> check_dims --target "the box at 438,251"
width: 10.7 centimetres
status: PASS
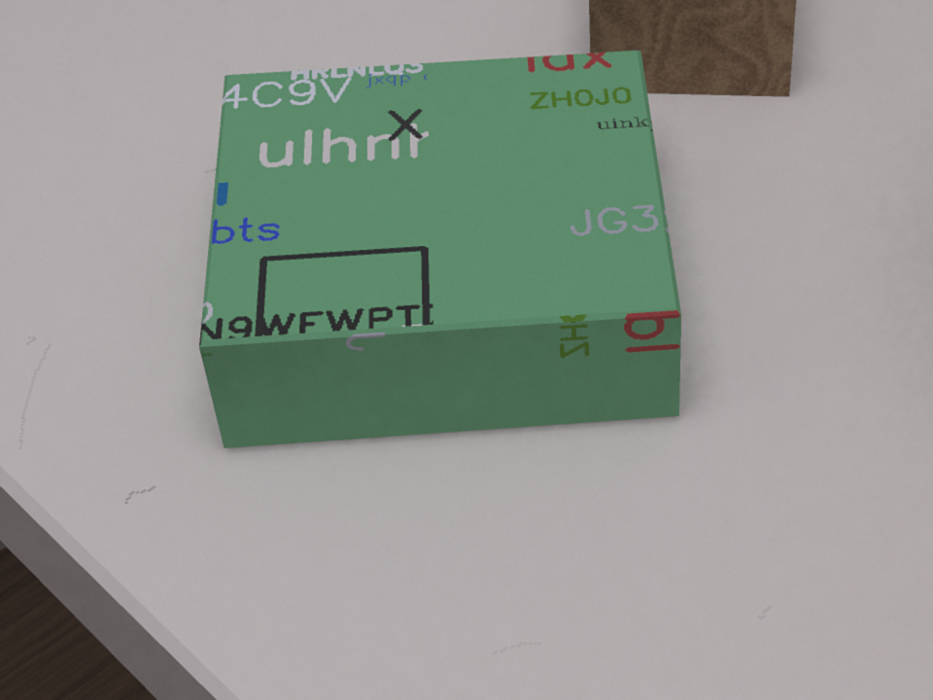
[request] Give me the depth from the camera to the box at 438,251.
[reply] 43.6 centimetres
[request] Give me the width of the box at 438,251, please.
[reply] 10.7 centimetres
